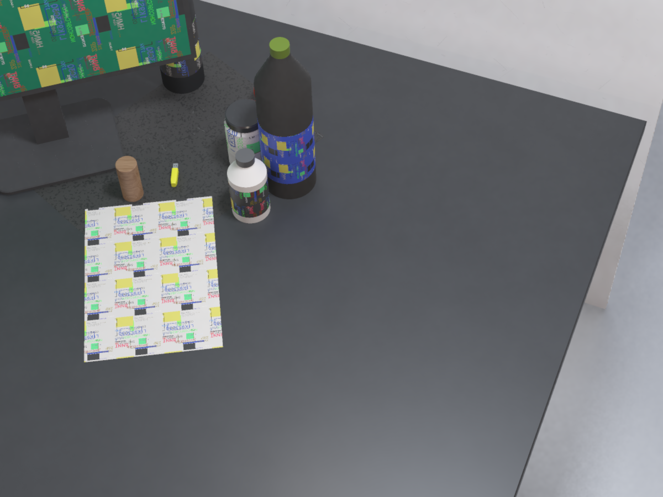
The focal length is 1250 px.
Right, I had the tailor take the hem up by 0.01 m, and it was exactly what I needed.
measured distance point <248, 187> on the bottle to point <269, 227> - 0.1 m
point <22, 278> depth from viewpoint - 1.99 m
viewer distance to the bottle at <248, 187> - 1.97 m
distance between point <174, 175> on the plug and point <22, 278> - 0.3 m
